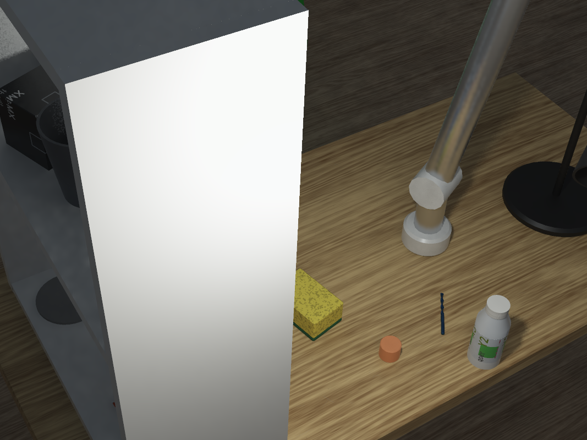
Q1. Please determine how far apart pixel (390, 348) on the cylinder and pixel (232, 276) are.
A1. About 45.8 centimeters apart.

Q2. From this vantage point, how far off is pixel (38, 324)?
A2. The depth is 126.5 centimeters.

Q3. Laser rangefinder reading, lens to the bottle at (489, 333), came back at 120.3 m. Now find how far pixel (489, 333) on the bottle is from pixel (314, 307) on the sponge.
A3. Approximately 23.5 centimeters.

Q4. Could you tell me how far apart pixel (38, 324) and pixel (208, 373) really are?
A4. Somewhere around 43 centimeters.

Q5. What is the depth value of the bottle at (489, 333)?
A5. That 120.3 m doesn't fit this picture. I'd estimate 120.3 centimeters.

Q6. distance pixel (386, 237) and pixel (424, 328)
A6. Just about 17.9 centimeters.

